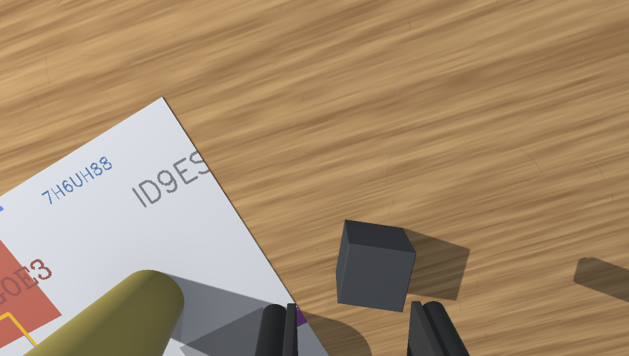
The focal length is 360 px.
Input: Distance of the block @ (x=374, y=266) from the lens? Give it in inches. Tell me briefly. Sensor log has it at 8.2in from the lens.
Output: 8.2in.
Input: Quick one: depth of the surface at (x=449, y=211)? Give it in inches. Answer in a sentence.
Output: It's 9.4in away.
